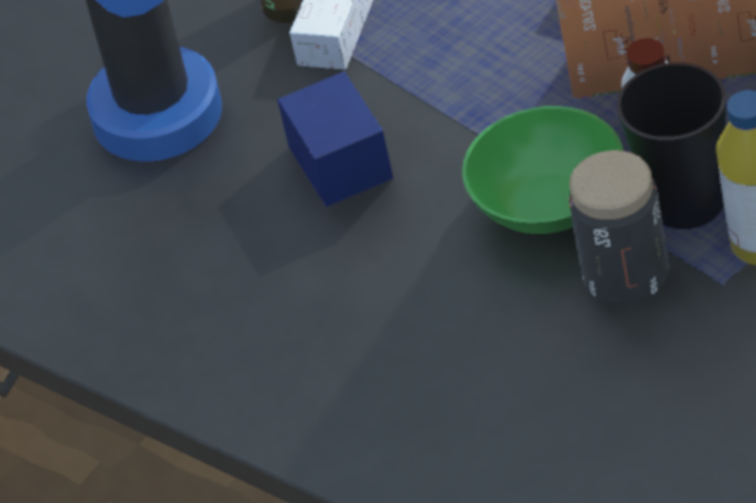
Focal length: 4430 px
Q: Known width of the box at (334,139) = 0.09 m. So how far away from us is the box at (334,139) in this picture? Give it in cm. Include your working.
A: Real size ≈ 9.0 cm, as given
Edge pixels: (294, 156), (376, 121)
Size in pixels = √((376 - 294)² + (156 - 121)²) = 89 px
Distance = focal length × real size / size in pixels = 4430 × 9.0 / 89 = 448.0 cm
